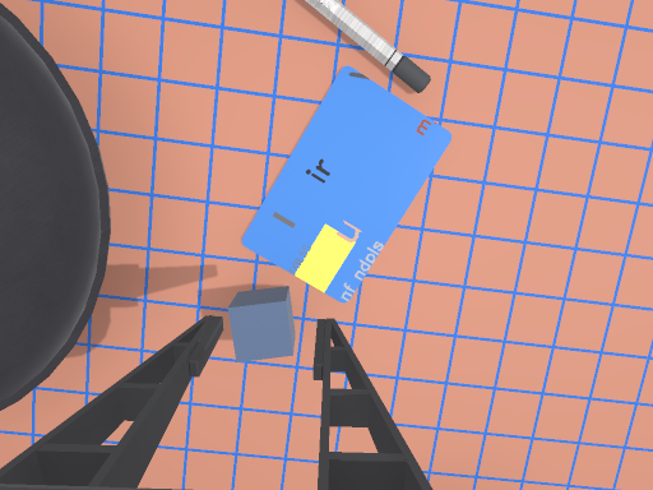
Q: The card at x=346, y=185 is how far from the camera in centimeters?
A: 17.8 cm
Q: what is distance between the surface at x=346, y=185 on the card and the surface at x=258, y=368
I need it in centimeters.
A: 9.1 cm
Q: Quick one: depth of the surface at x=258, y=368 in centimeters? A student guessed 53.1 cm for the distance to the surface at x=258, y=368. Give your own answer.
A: 19.1 cm
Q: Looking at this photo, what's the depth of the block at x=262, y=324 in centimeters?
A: 16.4 cm
